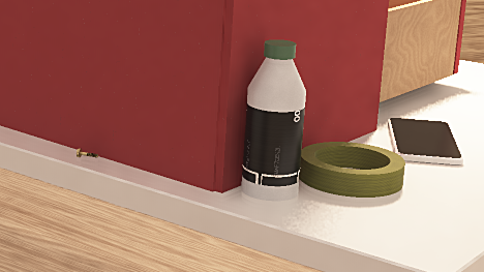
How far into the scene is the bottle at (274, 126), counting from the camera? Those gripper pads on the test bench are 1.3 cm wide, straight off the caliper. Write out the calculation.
Actual span ≈ 15.6 cm
Opposite edges: (269, 200), (280, 39)
Apparent span = √((280 − 269)² + (200 − 39)²) = 161 px
Focal length ≈ 1140 px
Distance = focal length × actual span ÷ apparent span = 1140 × 15.6 ÷ 161 = 110.5 cm
